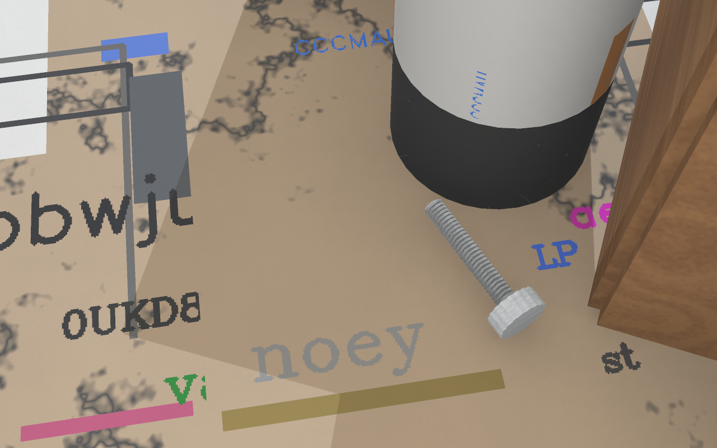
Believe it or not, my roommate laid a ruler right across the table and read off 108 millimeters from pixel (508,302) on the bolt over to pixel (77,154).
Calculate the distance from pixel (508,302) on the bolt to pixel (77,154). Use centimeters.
10.8

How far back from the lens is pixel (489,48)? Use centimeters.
16.2

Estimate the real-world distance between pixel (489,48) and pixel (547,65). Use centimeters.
1.1

